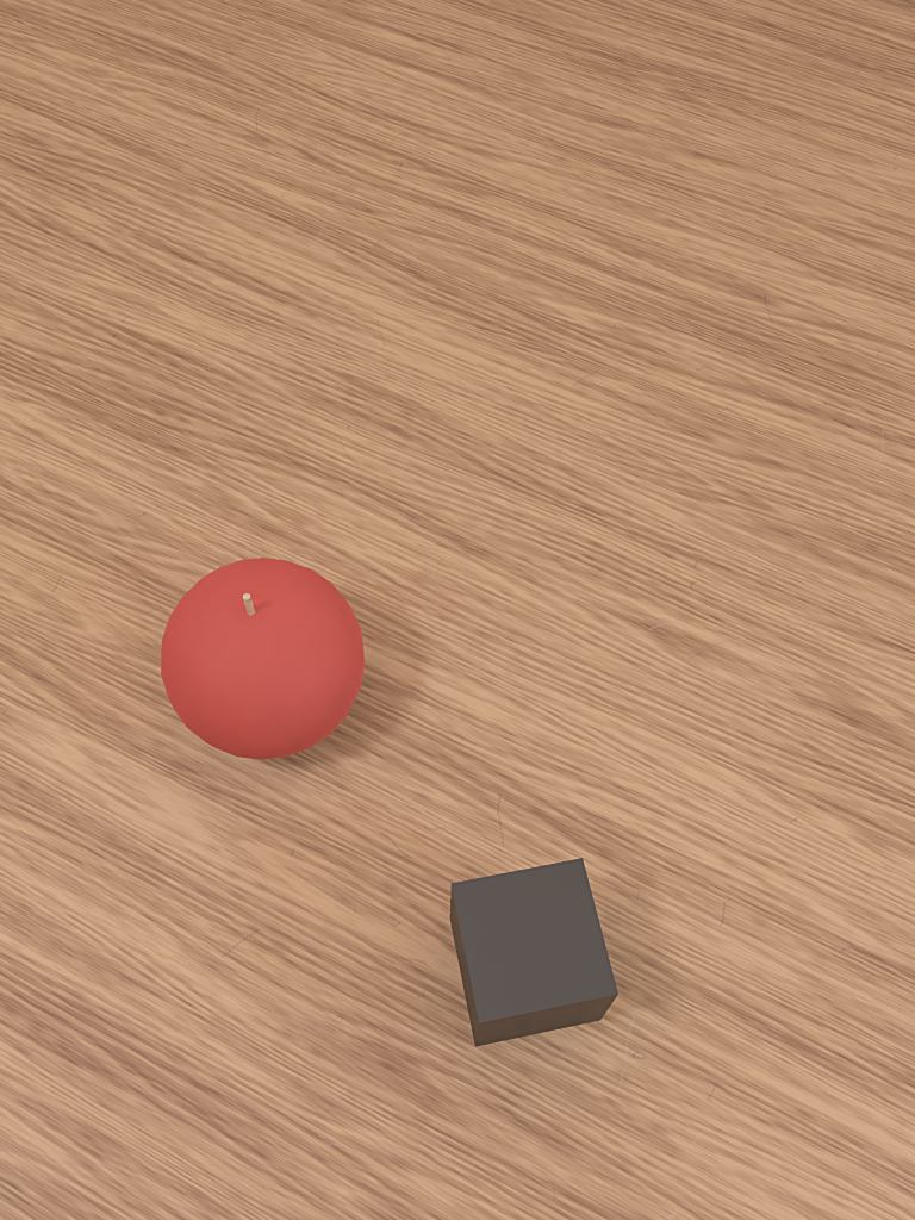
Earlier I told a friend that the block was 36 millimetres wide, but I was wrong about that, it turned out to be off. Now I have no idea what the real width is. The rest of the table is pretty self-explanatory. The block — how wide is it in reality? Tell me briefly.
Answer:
Close to 47 millimetres.
